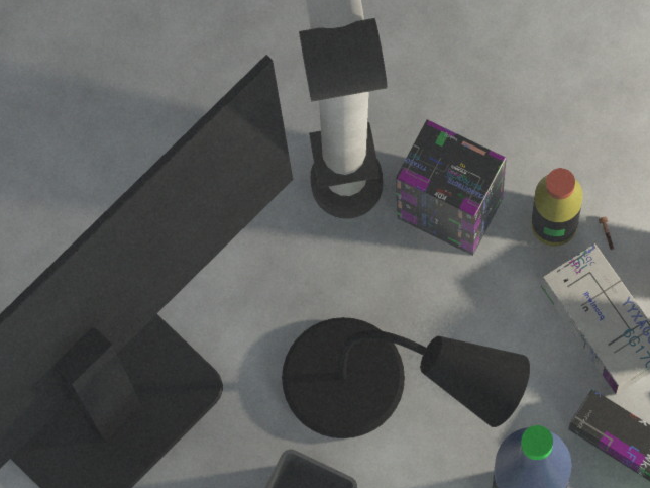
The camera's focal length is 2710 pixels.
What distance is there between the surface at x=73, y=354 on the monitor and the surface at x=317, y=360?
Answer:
0.35 m
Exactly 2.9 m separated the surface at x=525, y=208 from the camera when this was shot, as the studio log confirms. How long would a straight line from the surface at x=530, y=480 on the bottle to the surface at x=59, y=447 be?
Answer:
0.53 m
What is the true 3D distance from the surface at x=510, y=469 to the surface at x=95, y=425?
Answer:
0.44 m
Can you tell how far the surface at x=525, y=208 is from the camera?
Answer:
2.9 m
